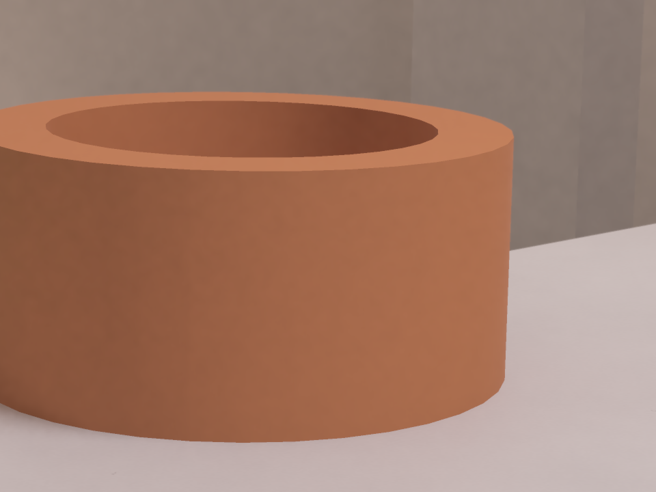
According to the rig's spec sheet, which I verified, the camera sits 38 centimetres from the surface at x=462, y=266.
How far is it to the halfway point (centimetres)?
19 centimetres.
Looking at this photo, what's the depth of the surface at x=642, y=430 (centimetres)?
37.8 centimetres.
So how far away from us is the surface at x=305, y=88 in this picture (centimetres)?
454.1 centimetres.
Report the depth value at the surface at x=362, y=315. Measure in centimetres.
36.7 centimetres.
